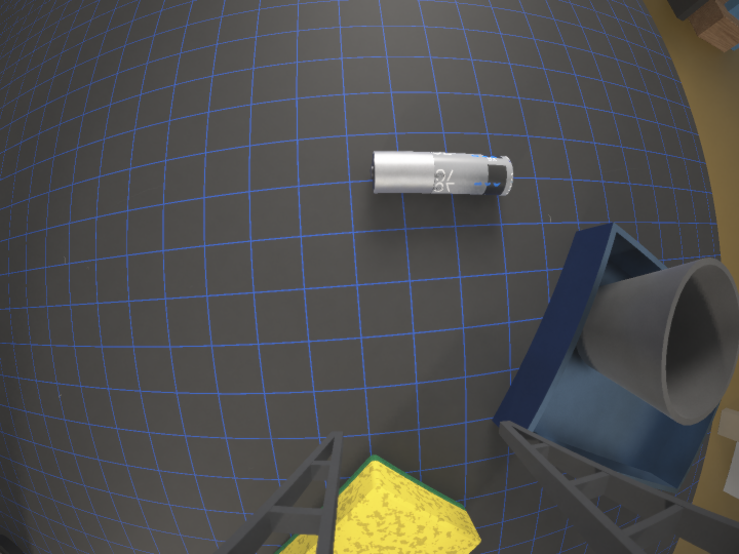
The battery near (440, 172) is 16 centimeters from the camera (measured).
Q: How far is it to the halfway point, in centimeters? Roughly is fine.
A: 8 centimeters
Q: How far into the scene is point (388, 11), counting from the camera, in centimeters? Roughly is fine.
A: about 18 centimeters
